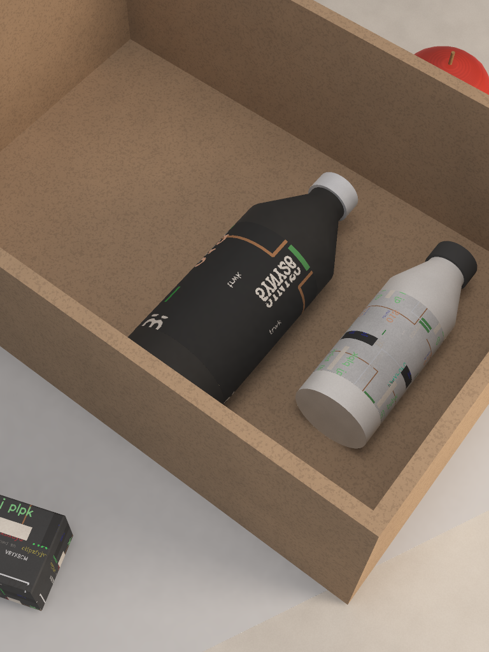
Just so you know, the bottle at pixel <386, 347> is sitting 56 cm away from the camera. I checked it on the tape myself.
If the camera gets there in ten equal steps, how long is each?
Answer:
Going by the figure you gave, it's 5.6 cm.
